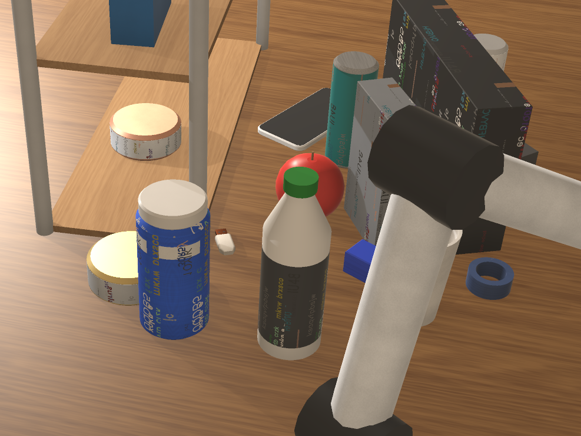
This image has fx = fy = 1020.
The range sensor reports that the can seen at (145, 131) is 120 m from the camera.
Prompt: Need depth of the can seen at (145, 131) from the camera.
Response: That 120 m doesn't fit this picture. I'd estimate 120 cm.

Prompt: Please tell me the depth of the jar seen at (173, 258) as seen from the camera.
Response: 91 cm

